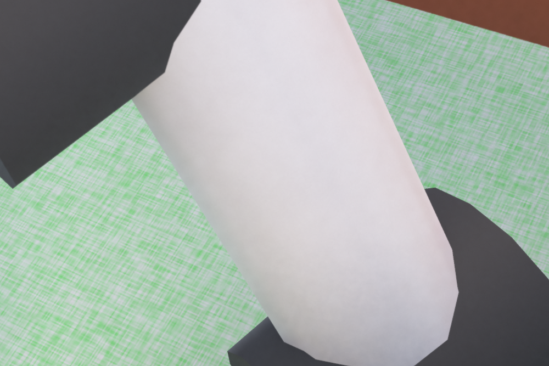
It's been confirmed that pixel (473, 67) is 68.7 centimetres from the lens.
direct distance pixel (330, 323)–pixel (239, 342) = 6.6 centimetres
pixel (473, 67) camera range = 68.7 centimetres
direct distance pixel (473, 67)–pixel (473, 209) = 28.3 centimetres
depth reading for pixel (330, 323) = 38 centimetres
